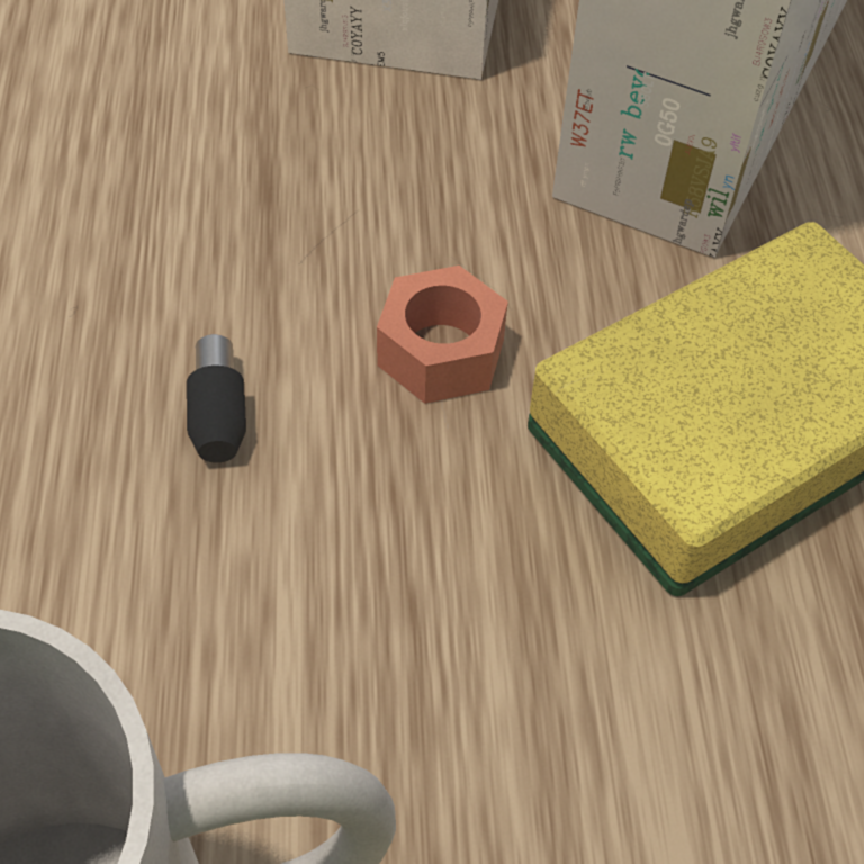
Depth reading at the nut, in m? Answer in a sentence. The camera is 0.366 meters from the nut.
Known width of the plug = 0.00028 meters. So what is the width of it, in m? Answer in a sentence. 0.00028 meters can't be right. It looks like about 0.015 meters.
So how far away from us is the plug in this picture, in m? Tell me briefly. About 0.334 meters.
